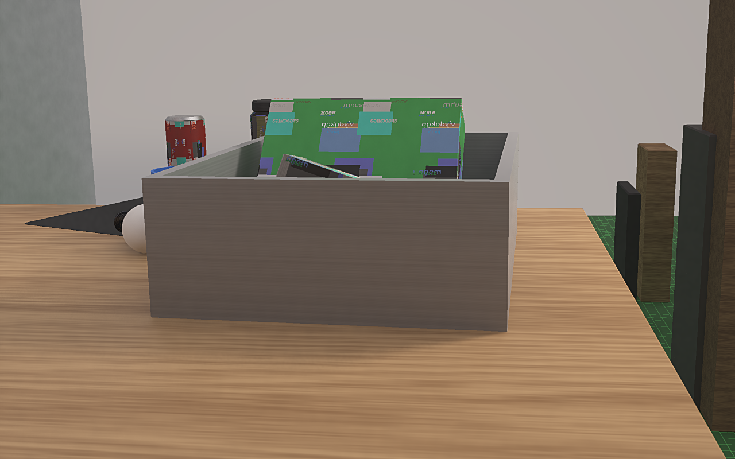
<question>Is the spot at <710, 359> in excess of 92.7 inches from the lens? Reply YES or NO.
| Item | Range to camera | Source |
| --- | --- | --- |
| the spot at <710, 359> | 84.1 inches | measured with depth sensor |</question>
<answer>NO</answer>
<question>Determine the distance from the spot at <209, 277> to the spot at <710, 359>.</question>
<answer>Around 69.9 inches</answer>
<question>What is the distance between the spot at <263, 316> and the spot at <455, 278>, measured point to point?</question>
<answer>Around 5.6 inches</answer>
